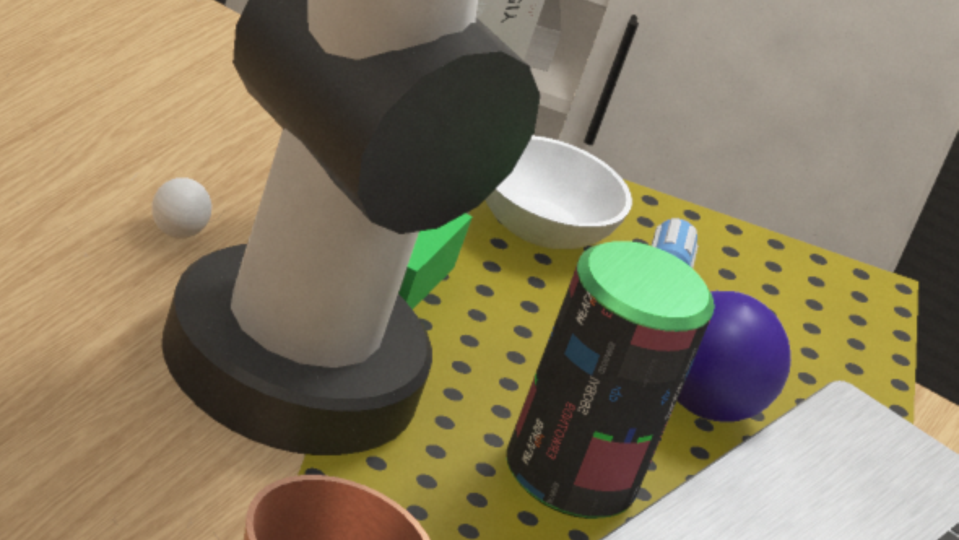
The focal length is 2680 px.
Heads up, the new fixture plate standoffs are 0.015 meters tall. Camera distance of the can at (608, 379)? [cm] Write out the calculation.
Real size ≈ 13.4 cm
Endpoints: (559, 512), (660, 249)
Size in the image = √((660 - 559)² + (512 - 249)²) = 282 px
Depth = focal length · real size / size in the image = 2680 · 13.4 / 282 = 127.3 cm
